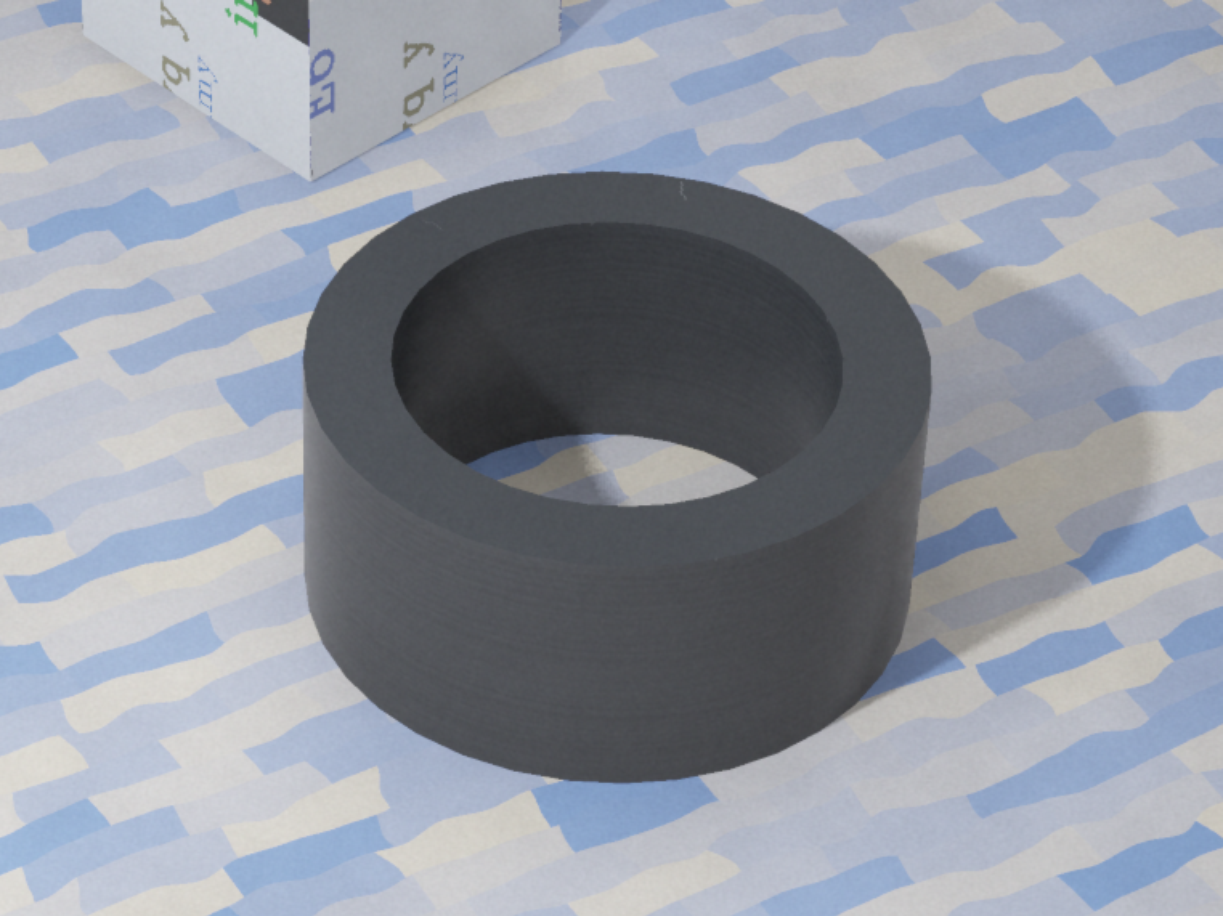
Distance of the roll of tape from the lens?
75.3 centimetres
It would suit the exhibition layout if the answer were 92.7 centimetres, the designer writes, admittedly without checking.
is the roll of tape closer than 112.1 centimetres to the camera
yes
